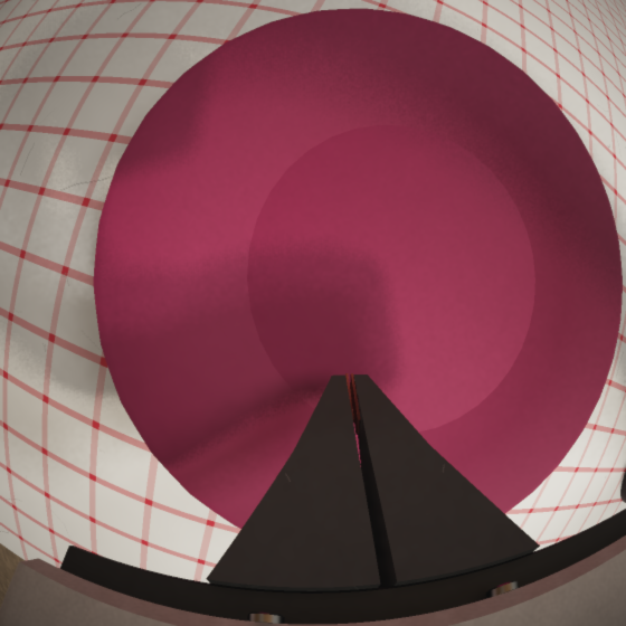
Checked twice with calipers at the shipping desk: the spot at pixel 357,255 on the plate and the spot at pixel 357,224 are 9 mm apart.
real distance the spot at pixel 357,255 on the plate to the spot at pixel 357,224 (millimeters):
9
